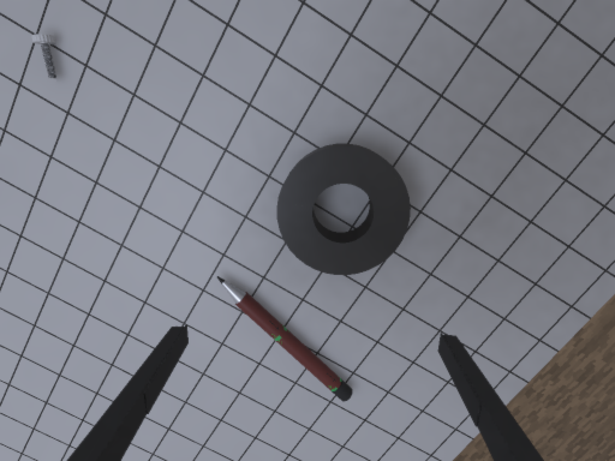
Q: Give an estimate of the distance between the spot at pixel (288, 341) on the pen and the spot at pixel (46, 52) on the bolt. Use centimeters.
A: 20.4
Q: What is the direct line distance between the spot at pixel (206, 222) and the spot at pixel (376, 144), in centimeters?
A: 10.7
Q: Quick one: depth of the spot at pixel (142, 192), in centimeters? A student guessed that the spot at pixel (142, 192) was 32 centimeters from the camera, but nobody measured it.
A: 21.5
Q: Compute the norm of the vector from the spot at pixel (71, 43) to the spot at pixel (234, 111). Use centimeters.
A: 9
